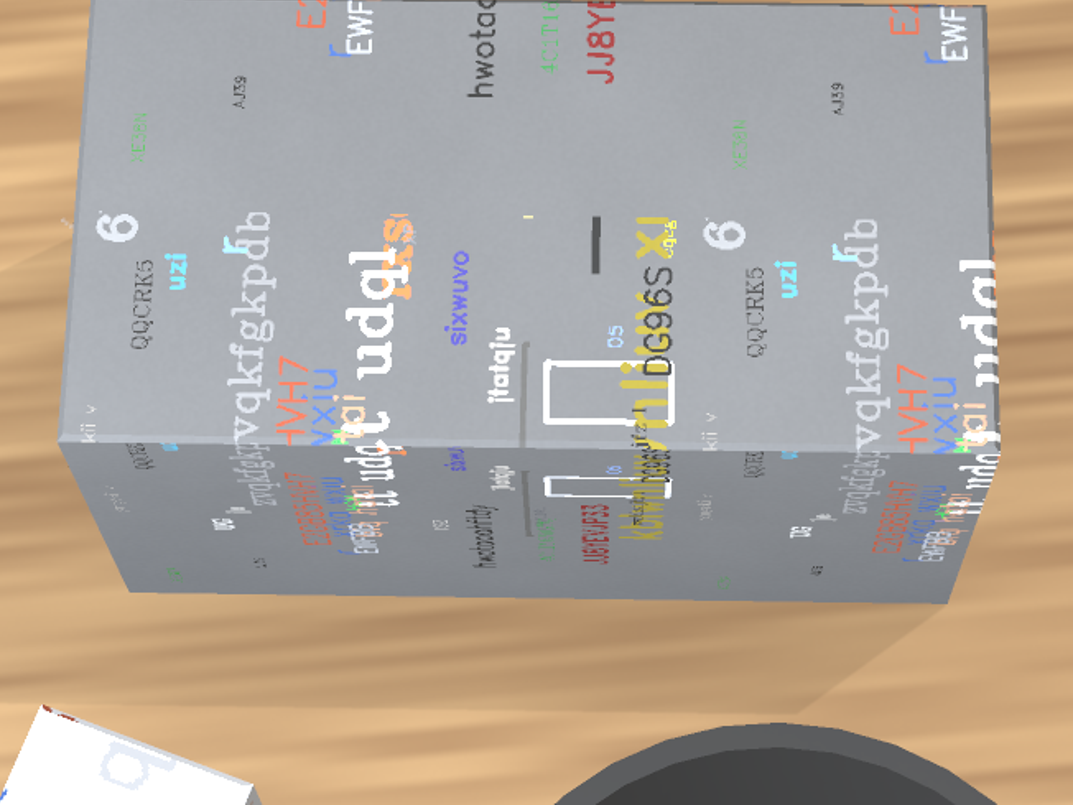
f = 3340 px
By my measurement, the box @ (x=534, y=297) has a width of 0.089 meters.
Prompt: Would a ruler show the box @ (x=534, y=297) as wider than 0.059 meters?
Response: yep

